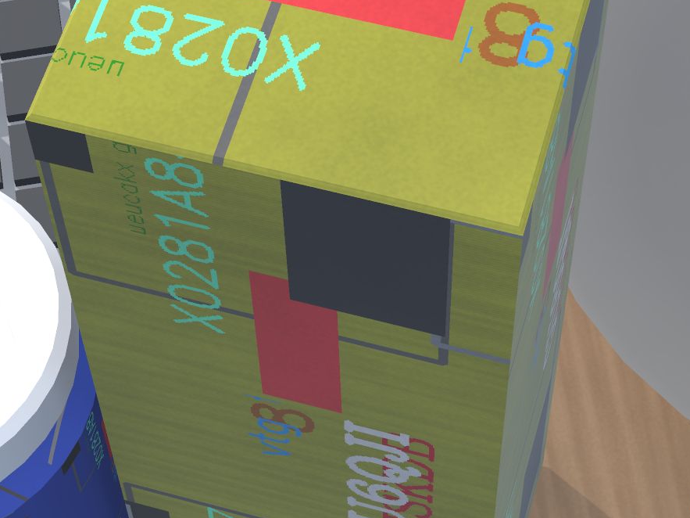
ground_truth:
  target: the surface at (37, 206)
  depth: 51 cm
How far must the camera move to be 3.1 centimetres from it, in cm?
47.9

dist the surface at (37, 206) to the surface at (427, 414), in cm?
19.5

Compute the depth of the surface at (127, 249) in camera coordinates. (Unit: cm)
32

